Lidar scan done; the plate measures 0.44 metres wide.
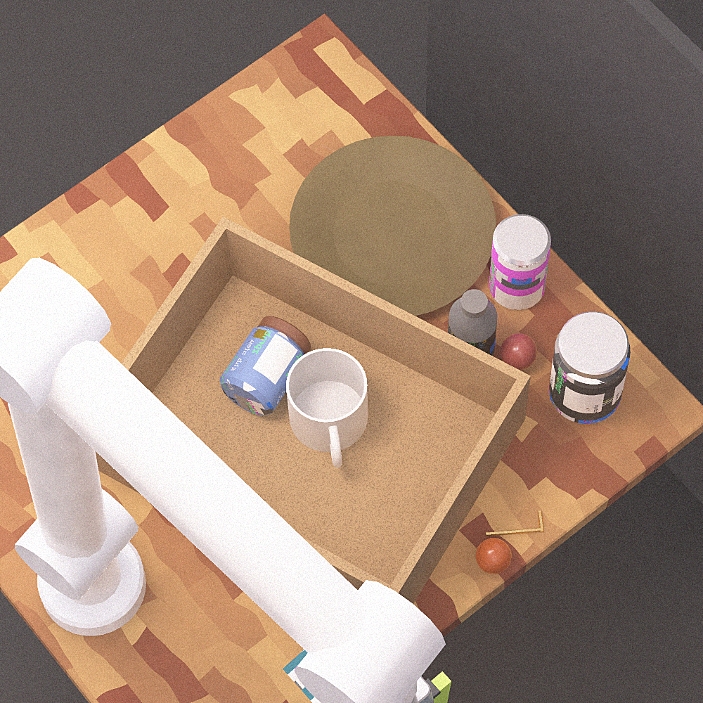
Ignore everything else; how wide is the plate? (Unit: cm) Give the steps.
Physical span: about 44.0 cm (as stated)
There's nothing to calculate: the width is 44.0 cm.
